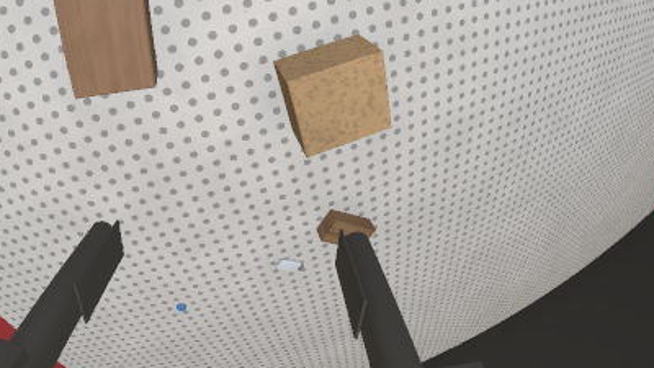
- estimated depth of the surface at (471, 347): 77.3 cm
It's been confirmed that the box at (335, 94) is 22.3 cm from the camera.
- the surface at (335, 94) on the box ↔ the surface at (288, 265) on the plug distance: 19.1 cm
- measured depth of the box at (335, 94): 22.3 cm
